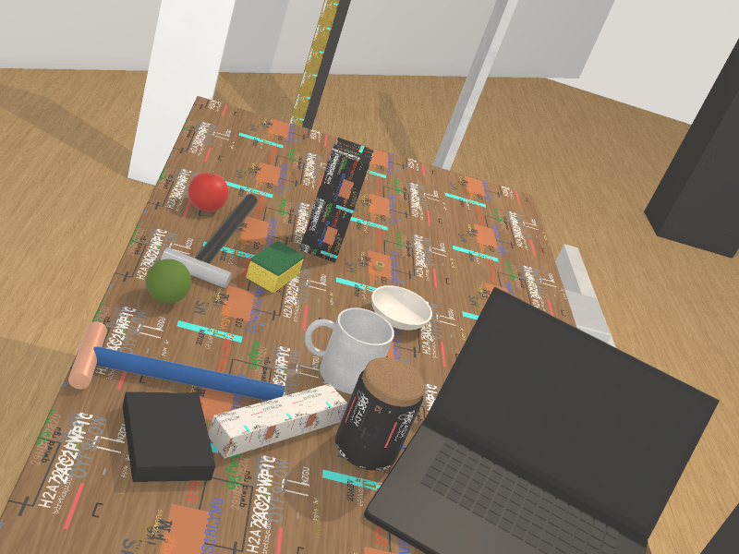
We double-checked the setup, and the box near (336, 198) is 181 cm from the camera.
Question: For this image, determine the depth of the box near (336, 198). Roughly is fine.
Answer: 181 cm

